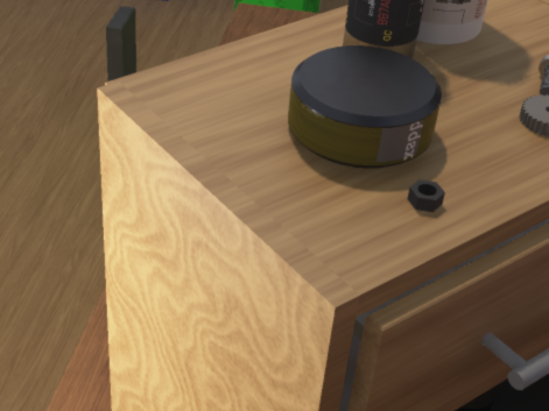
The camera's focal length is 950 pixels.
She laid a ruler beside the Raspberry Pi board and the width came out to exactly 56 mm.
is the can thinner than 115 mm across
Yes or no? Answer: yes
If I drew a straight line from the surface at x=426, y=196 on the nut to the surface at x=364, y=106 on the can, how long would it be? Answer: roughly 60 mm
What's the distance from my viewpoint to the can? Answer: 517 mm from the camera.
